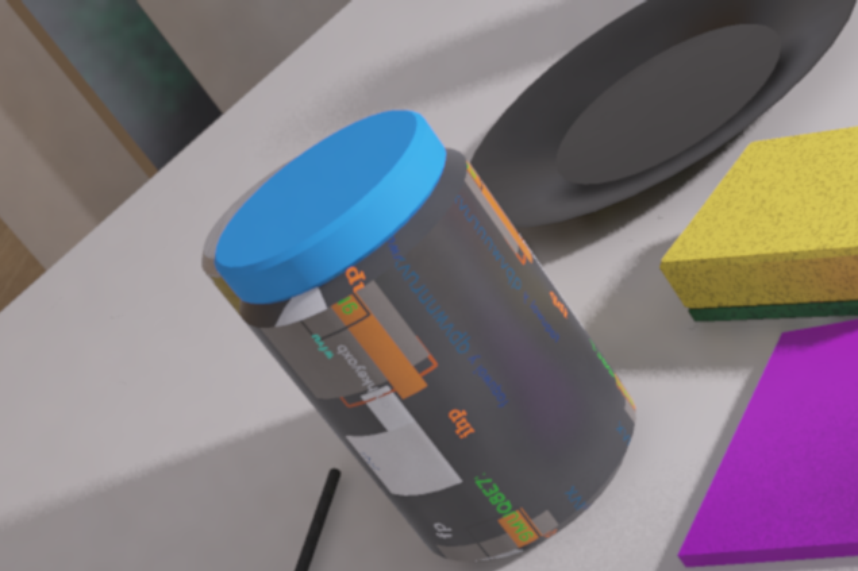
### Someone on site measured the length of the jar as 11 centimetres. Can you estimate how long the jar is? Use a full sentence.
The true length of the jar, not its pixel size, is 11 centimetres.

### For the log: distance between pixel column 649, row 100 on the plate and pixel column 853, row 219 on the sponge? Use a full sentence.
The straight-line distance between pixel column 649, row 100 on the plate and pixel column 853, row 219 on the sponge is 18.4 centimetres.

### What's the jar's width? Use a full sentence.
The jar measures 6.2 centimetres across.

